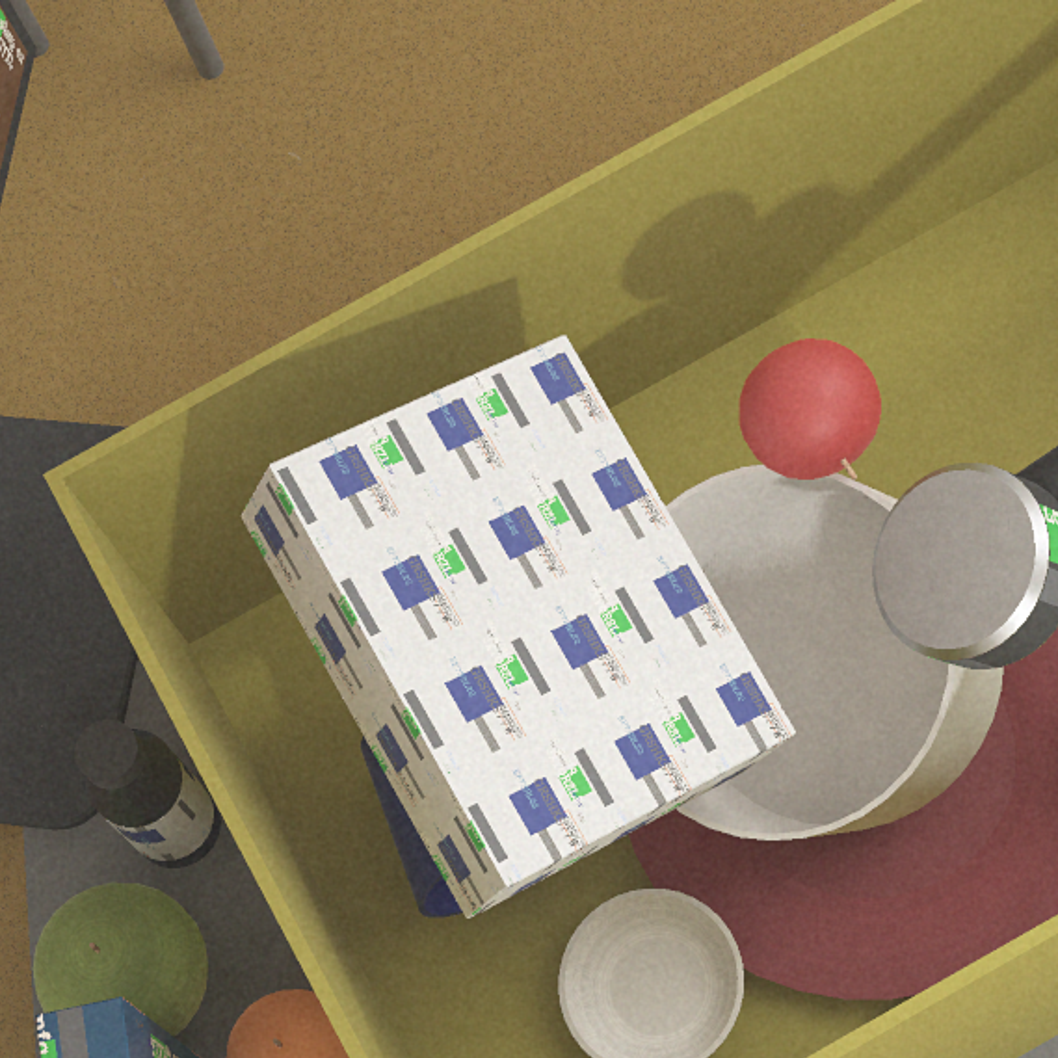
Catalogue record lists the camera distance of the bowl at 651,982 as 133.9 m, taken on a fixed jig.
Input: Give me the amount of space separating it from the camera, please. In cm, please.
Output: That 133.9 m doesn't fit this picture. I'd estimate 133.9 cm.
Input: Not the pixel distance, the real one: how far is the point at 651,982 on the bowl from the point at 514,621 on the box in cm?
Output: About 23 cm apart.
